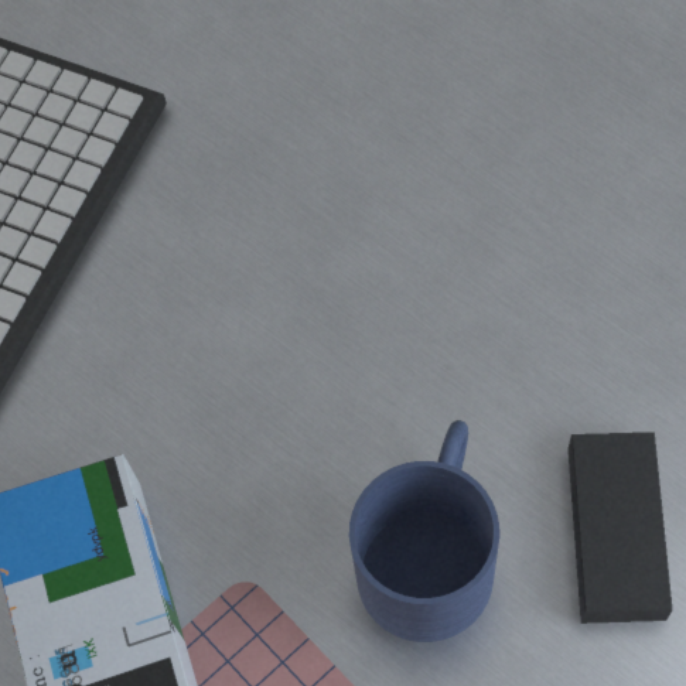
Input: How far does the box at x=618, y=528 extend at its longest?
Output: ~10.5 cm
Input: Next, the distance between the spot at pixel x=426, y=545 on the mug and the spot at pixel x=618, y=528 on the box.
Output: ~10.5 cm
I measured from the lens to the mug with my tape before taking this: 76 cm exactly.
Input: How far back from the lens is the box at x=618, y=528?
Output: ~74.4 cm
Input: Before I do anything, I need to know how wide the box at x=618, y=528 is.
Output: ~4.8 cm
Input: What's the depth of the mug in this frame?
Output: 76 cm
